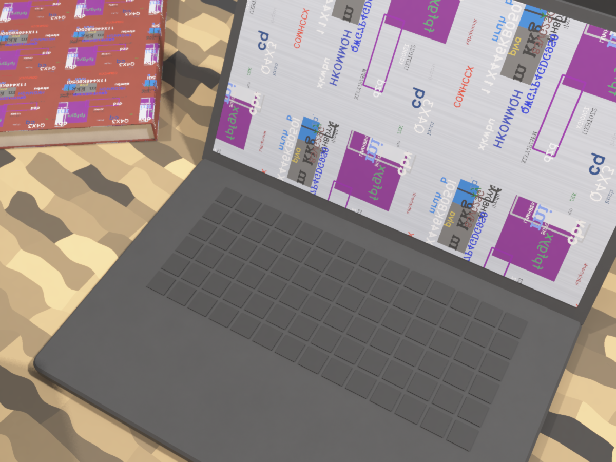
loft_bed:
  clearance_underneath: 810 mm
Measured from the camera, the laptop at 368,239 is 603 mm away.
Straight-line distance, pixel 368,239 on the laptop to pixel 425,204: 55 mm.
